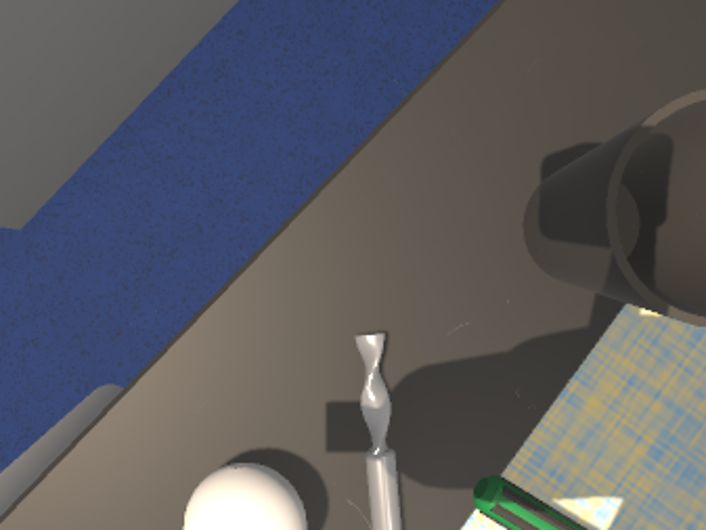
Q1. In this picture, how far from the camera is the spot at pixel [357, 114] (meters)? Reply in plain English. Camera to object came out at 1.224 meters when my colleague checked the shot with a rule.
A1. The depth of the spot at pixel [357, 114] is 1.224 m.

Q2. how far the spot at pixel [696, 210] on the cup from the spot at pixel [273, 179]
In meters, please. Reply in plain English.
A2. The straight-line distance between the spot at pixel [696, 210] on the cup and the spot at pixel [273, 179] is 0.969 m.

